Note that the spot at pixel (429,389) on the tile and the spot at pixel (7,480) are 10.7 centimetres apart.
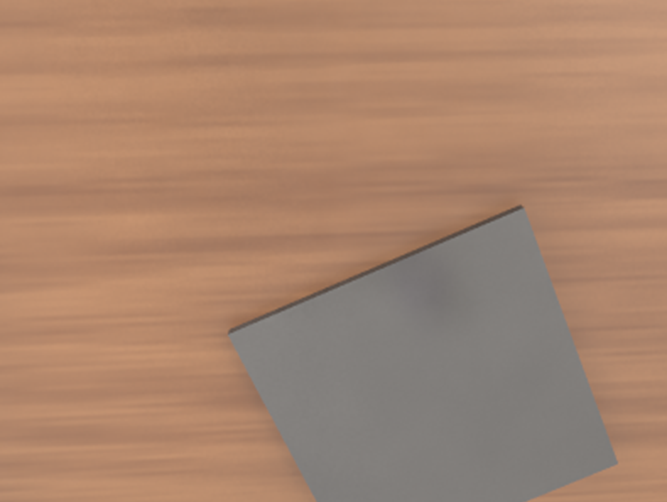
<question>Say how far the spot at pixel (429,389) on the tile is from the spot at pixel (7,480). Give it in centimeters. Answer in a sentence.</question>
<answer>The segment joining the spot at pixel (429,389) on the tile and the spot at pixel (7,480) has a length of 10.7 centimetres.</answer>
